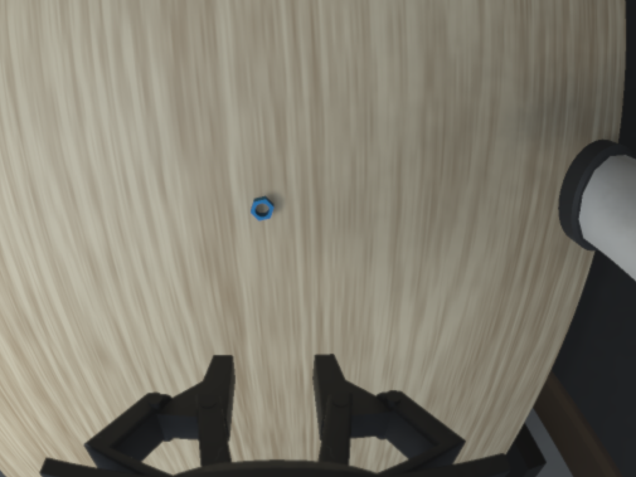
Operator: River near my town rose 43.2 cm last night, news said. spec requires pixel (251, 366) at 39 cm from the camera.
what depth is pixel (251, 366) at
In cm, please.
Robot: 29.7
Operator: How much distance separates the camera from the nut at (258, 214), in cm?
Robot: 23.6
